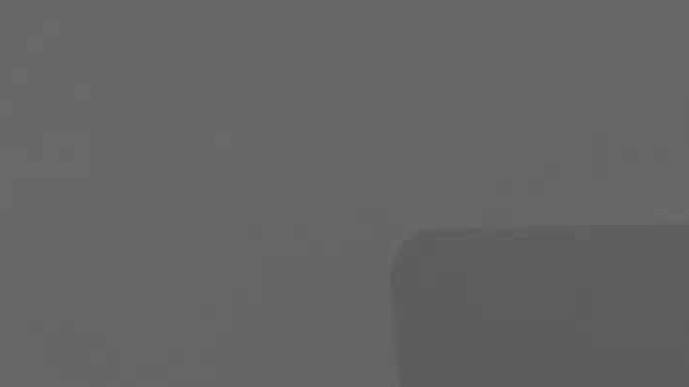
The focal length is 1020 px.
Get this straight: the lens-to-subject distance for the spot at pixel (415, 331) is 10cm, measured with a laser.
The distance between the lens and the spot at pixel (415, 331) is 10cm.
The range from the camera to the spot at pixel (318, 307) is 10cm.
